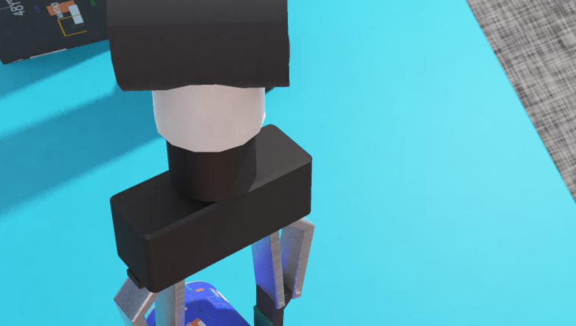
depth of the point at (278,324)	28.5 inches
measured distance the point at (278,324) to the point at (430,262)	16 inches
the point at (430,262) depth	43.2 inches
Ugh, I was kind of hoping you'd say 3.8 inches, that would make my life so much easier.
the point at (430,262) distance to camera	43.2 inches
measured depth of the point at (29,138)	45.4 inches
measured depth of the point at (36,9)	43.4 inches
